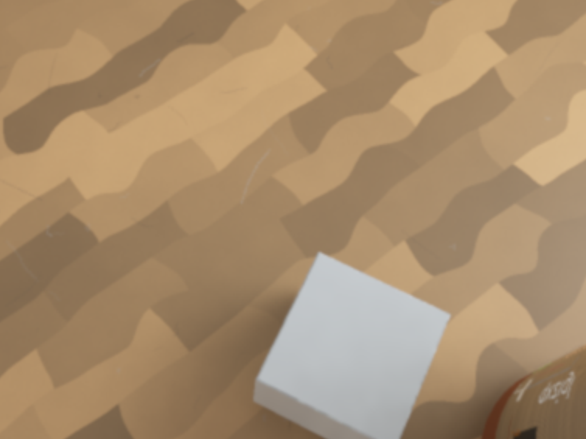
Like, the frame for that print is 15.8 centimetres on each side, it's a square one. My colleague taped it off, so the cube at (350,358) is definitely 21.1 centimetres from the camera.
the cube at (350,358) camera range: 21.1 centimetres
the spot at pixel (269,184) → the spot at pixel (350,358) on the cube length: 8 centimetres
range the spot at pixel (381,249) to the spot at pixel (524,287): 4.7 centimetres
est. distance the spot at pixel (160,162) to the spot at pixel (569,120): 14.5 centimetres
